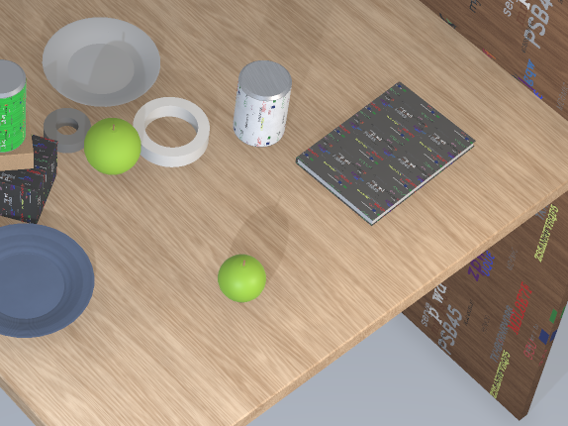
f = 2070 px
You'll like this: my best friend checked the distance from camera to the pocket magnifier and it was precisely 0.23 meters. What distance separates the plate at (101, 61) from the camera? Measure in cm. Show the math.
Physical span: about 17.0 cm
Edge pixels: (43, 61), (159, 61)
Span in the image = 159 - 43 = 116 px
Depth = focal length * physical span / span in the image = 2070 * 17.0 / 116 = 303.4 cm
